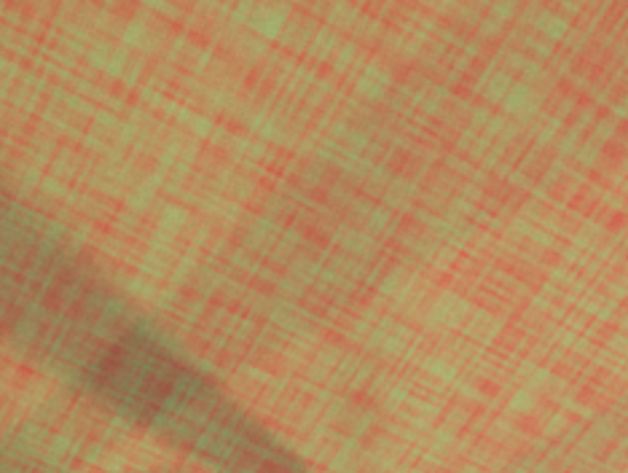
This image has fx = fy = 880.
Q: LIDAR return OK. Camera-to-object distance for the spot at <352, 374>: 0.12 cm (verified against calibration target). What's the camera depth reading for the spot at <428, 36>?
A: 0.106m, roughly.
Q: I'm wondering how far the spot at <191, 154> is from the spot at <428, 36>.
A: Approximately 0.031m.
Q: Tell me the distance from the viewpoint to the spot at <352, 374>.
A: That 0.12 cm doesn't fit this picture. I'd estimate 0.121m.
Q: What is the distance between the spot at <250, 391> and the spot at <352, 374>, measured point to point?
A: Somewhere around 0.014m.
